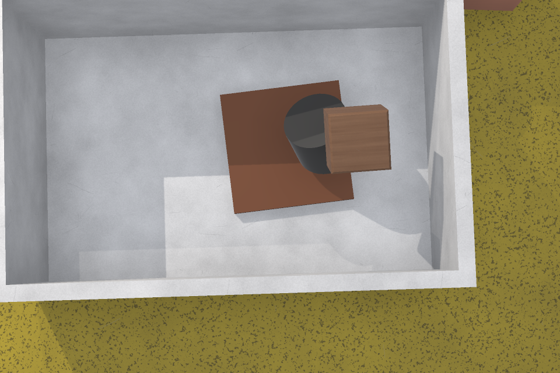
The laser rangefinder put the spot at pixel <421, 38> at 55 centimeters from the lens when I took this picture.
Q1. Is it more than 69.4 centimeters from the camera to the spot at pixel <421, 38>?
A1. nope

